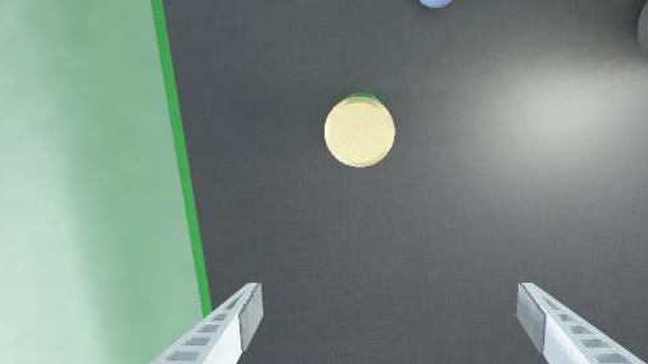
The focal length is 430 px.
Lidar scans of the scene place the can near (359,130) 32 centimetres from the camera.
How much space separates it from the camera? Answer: 32 centimetres
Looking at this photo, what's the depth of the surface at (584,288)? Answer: about 46.8 centimetres
